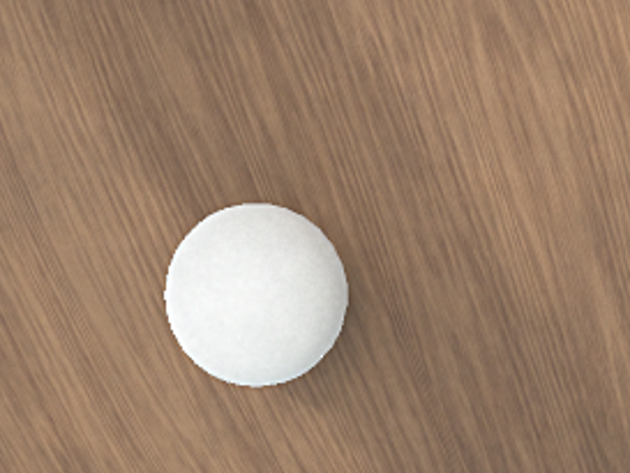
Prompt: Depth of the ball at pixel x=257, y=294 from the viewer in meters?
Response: The depth is 0.2 metres.

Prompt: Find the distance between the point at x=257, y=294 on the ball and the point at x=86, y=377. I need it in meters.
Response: Estimated: 0.117 metres.

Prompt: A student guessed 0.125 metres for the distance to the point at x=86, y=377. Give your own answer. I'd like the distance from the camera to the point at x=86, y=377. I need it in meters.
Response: It's about 0.28 metres away.

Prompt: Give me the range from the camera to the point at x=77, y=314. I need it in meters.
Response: It's 0.272 metres away.

